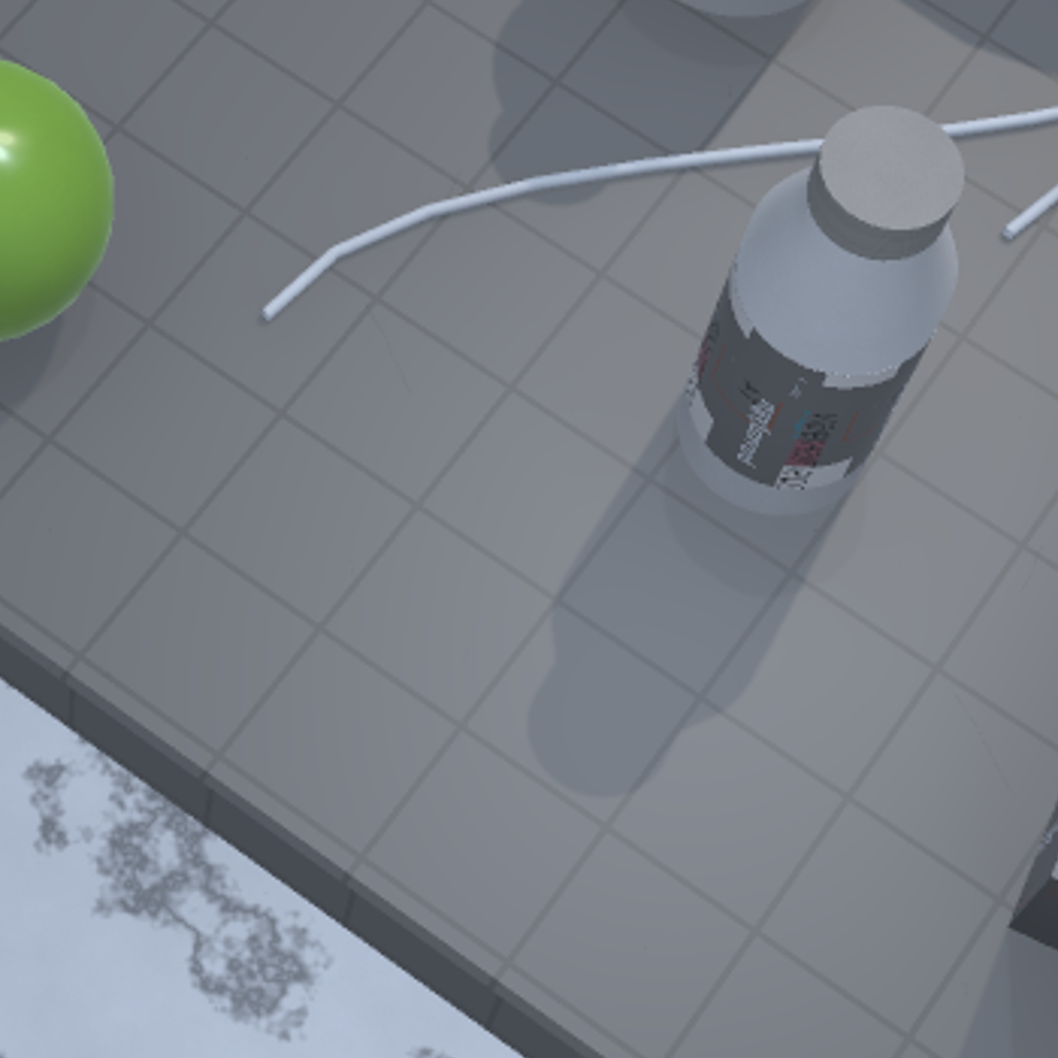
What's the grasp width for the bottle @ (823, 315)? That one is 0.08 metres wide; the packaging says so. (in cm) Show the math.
Actual size = 8.0 cm (from the question)
There's nothing to calculate: the width is 8.0 cm.
